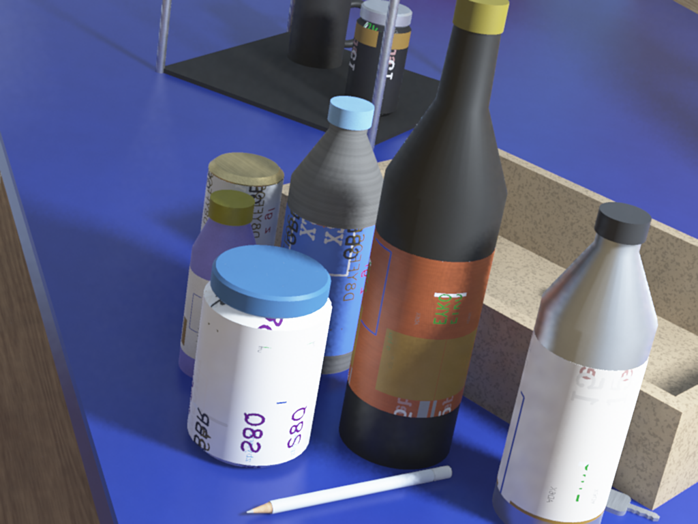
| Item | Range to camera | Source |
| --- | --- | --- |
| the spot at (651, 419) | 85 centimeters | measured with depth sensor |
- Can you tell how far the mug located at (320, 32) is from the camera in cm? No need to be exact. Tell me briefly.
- Along the camera's viewing axis, the mug located at (320, 32) is 157 centimeters out.
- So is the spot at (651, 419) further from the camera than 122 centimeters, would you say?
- no
